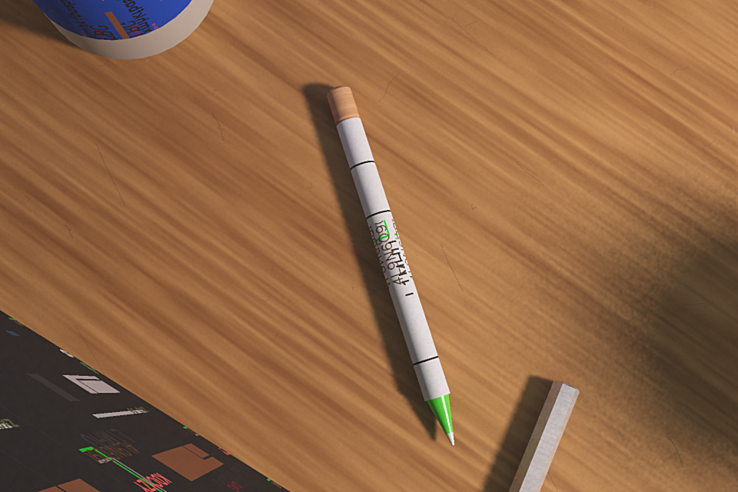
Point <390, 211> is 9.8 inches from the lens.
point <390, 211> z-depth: 9.8 inches
